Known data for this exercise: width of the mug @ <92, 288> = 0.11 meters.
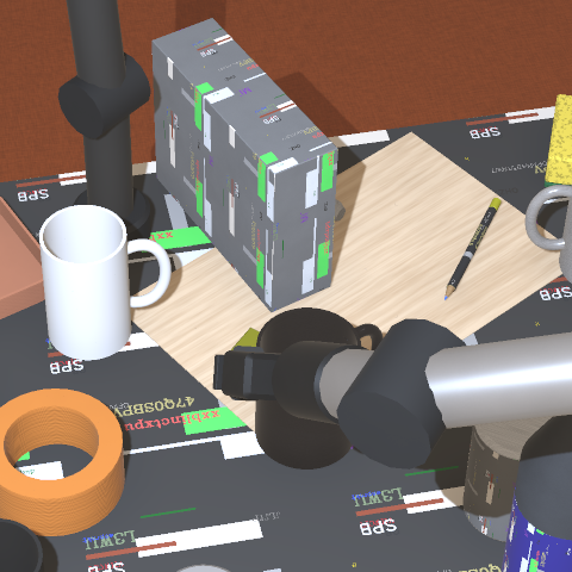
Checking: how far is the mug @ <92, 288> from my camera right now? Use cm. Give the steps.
True size = 11.0 cm, as given
Opposite edges: (45, 286), (170, 274)
Size in pixels = sqrt((170 - 45)^2 + (286 - 274)^2) = 126 px
Focal length ≈ 1980 px
Depth = focal length * true size / size in pixels = 1980 * 11.0 / 126 = 172.9 cm
